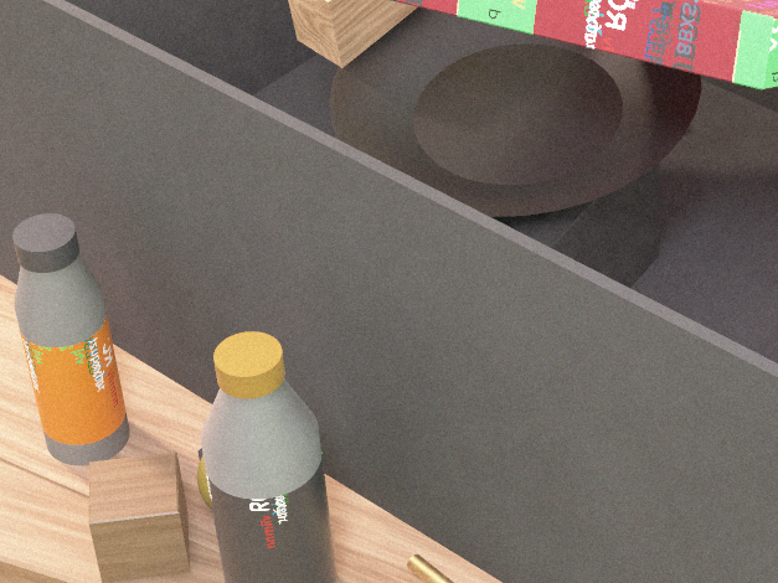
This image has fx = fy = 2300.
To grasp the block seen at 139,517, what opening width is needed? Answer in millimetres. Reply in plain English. Just about 46 mm.
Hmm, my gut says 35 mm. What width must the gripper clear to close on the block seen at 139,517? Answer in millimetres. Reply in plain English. I'd estimate 46 mm.
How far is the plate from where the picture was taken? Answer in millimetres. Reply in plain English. That's 1237 mm.
